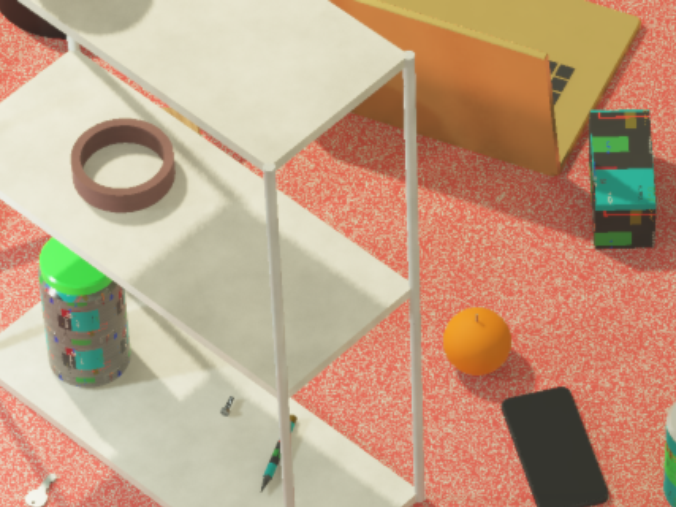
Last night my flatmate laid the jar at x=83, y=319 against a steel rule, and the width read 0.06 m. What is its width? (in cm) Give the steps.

Actual size = 6.0 cm, as given
So the width is 6.0 cm.
